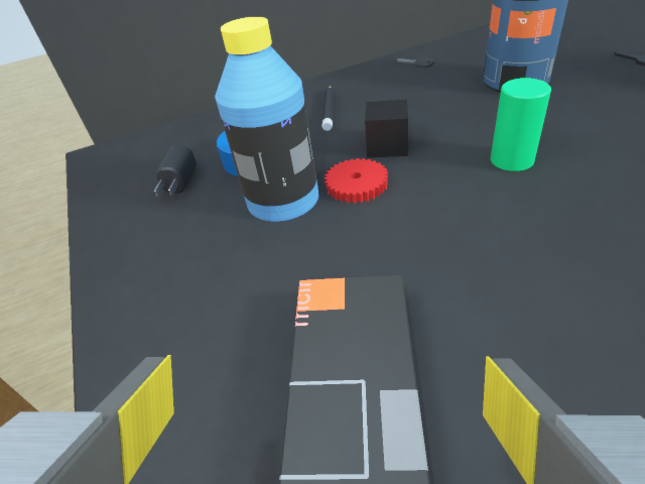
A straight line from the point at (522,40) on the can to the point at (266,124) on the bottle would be 28 centimeters long.
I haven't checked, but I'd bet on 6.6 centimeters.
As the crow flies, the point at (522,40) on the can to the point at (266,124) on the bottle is 28 centimeters.
